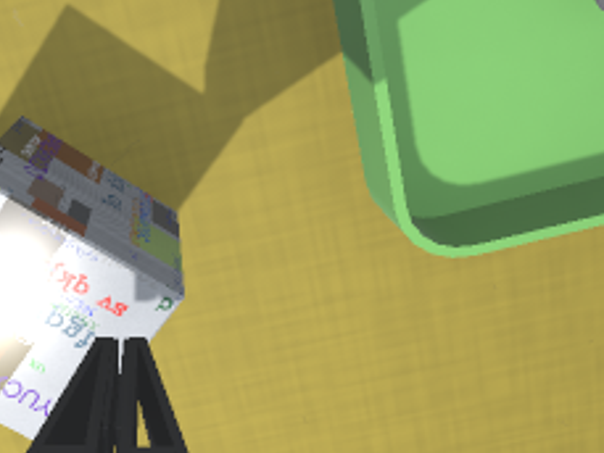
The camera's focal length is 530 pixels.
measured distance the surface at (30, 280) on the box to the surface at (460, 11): 147 millimeters.
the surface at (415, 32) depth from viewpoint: 171 millimeters.
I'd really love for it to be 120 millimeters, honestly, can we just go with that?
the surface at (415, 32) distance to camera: 171 millimeters.
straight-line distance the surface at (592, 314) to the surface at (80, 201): 194 millimeters.
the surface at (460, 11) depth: 171 millimeters.
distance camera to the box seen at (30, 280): 123 millimeters.
